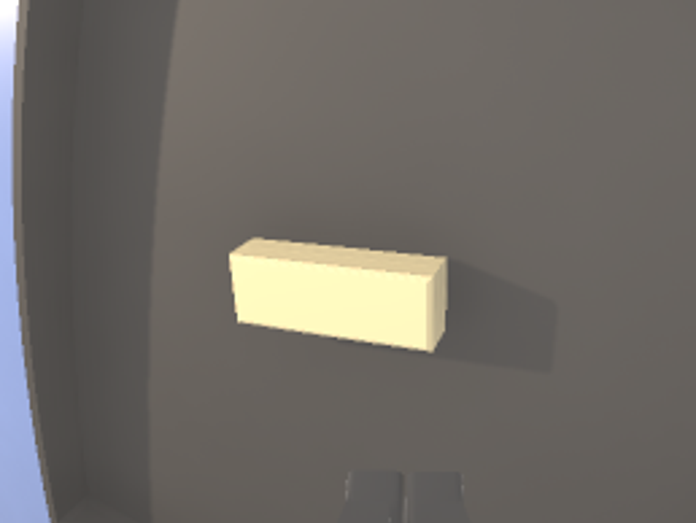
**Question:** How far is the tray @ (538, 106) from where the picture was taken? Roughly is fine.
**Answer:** 0.16 m

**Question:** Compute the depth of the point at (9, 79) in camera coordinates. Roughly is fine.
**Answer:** 0.23 m

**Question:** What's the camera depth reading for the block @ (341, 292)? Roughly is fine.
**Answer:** 0.18 m

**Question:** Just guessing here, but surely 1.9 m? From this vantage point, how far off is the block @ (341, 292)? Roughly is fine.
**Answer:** 0.18 m

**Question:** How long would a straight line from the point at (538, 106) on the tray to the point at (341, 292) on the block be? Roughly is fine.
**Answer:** 0.07 m

